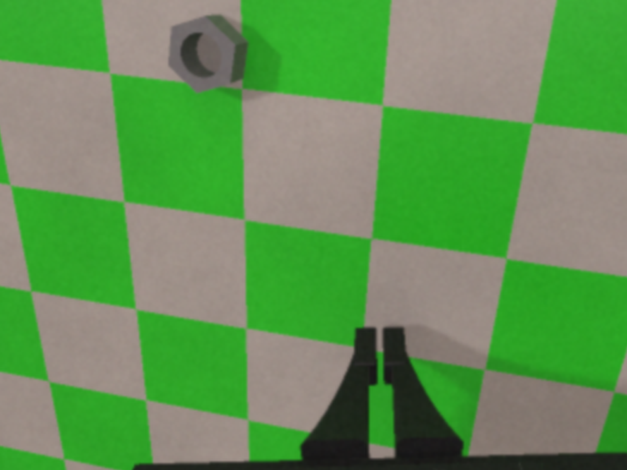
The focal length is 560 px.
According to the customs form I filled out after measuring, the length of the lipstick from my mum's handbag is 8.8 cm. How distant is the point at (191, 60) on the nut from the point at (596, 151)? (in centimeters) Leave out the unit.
10.2
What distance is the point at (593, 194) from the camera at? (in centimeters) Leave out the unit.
13.1
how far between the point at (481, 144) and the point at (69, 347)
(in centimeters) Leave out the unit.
15.3
